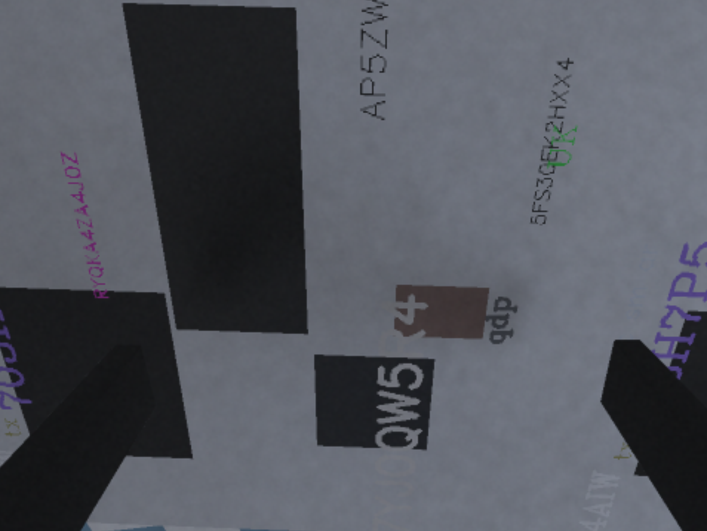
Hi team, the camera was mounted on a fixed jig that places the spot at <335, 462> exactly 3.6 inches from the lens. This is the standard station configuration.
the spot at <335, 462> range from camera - 3.6 inches
